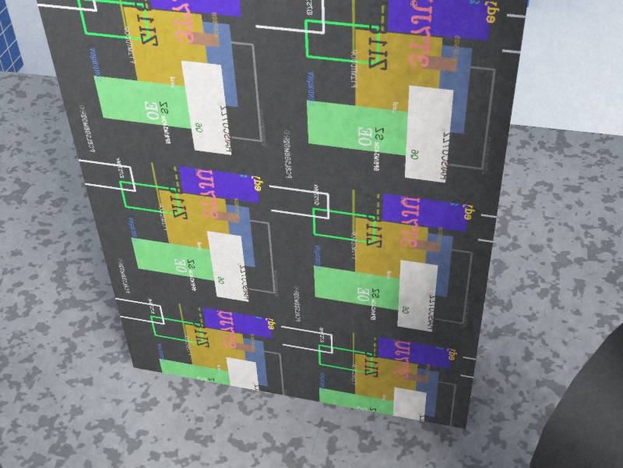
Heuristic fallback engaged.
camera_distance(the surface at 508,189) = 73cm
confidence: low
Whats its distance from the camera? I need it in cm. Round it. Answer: About 63cm.
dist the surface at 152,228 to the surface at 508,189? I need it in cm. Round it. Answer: Roughly 29cm.
